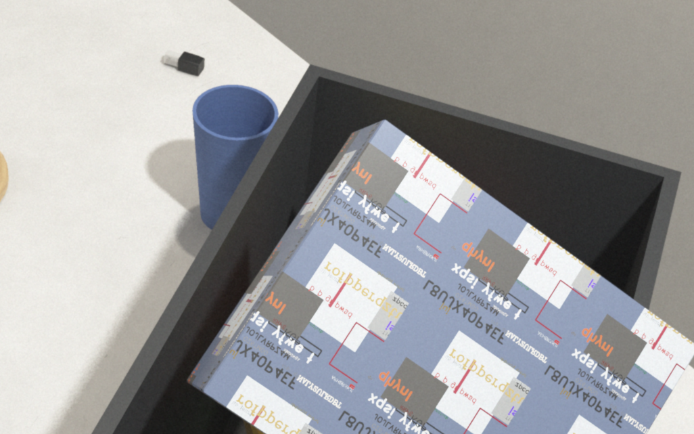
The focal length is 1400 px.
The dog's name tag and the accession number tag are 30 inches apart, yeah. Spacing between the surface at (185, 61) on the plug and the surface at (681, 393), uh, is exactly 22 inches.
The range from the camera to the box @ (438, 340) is 29 inches.
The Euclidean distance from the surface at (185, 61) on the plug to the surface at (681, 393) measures 22 inches.
